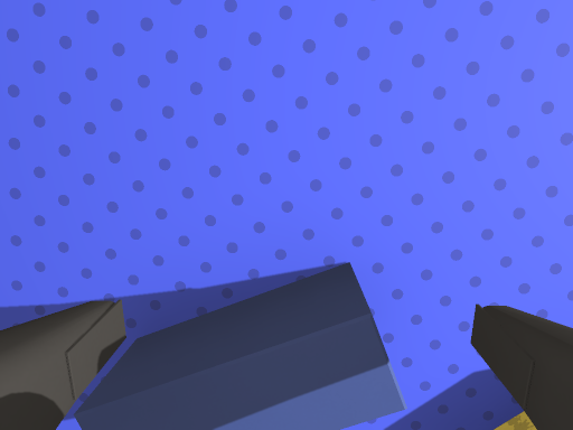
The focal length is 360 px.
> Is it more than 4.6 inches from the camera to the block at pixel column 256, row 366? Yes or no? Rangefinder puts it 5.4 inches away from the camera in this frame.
yes
